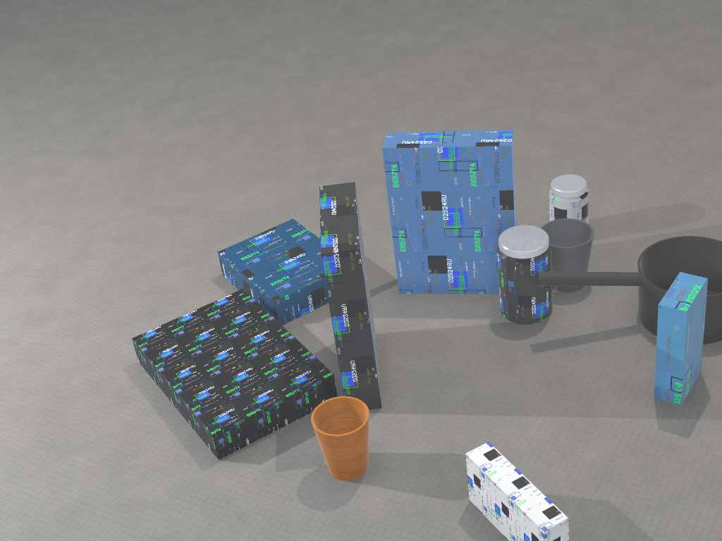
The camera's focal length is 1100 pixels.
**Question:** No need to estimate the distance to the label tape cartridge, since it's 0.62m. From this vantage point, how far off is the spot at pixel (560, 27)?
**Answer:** 2.81m.

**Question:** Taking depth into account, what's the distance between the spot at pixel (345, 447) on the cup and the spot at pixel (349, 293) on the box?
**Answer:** 0.22m.

